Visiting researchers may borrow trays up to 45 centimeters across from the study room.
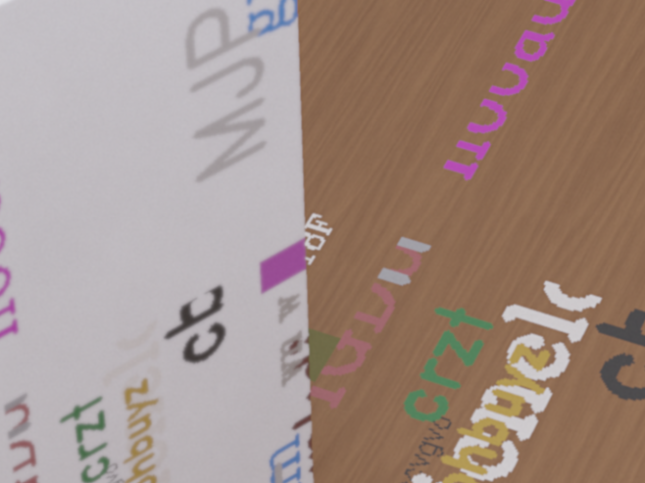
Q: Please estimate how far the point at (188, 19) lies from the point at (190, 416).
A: approx. 9.4 centimeters
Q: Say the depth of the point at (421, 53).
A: approx. 86.4 centimeters
